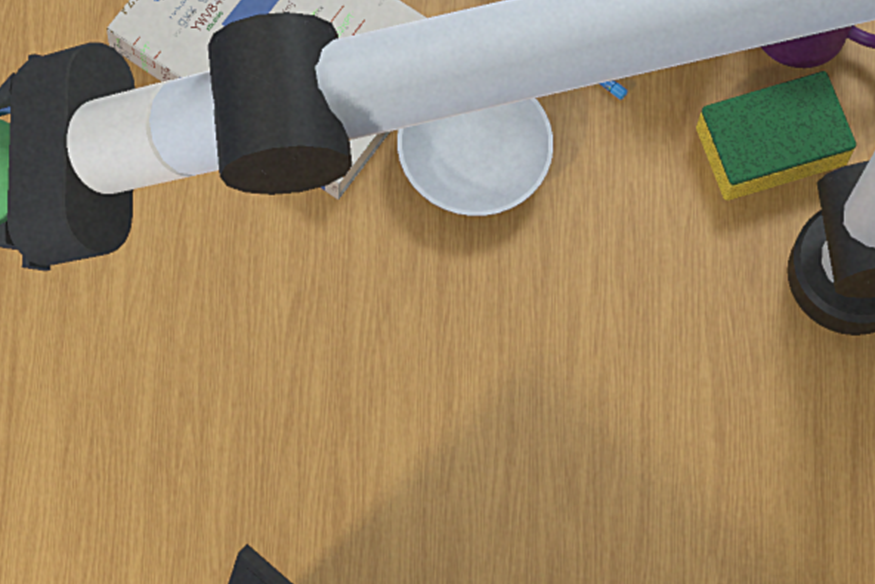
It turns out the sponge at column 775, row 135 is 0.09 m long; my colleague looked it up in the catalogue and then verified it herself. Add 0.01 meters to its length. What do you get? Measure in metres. 0.1
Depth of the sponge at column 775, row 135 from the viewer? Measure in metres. 1.73
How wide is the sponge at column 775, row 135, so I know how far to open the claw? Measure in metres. 0.06
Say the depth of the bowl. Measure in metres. 1.76
